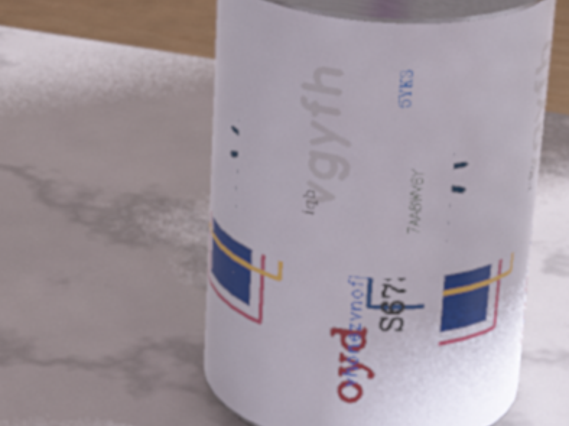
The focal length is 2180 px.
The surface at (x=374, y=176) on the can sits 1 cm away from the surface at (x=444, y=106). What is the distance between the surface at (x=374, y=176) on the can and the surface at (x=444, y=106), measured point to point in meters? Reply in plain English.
From the surface at (x=374, y=176) on the can to the surface at (x=444, y=106) it is 0.01 m.
